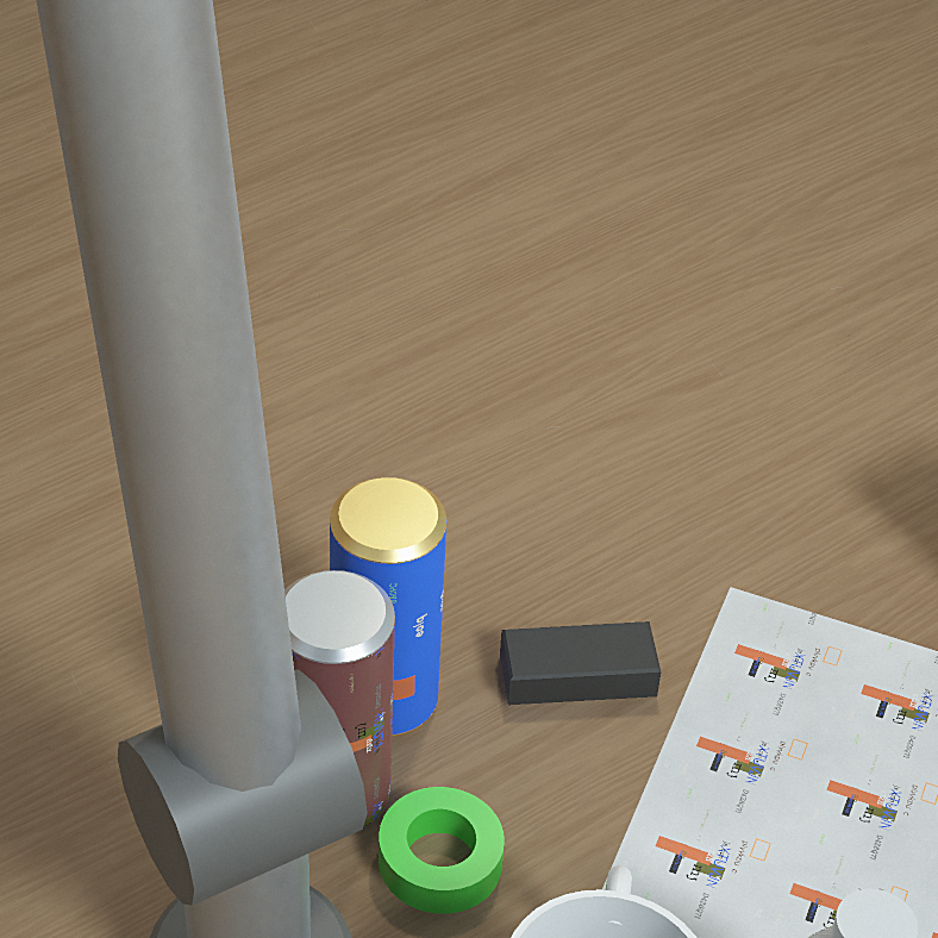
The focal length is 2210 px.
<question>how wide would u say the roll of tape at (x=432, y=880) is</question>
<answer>5.6cm</answer>
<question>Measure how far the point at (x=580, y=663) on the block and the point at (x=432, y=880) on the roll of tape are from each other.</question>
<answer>14.5cm</answer>
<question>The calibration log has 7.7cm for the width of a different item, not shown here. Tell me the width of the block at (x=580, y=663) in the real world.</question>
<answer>3.7cm</answer>
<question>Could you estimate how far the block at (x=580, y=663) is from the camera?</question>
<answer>108cm</answer>
